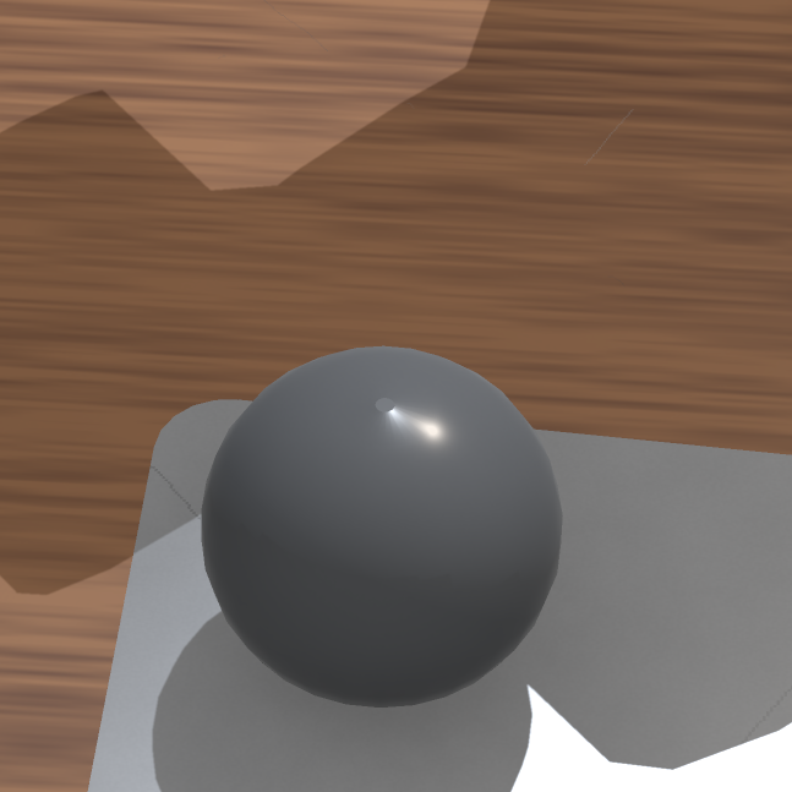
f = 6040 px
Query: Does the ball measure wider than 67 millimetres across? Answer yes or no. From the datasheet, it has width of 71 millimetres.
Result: Yes
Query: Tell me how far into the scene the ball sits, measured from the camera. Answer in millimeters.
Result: The ball sits 1170 millimetres from the camera.
